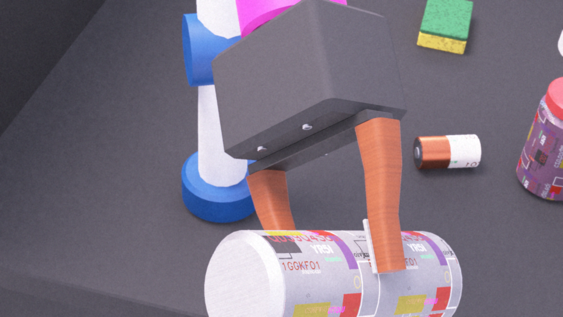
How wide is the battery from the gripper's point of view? 3 cm
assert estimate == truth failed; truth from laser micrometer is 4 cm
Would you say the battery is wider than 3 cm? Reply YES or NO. YES
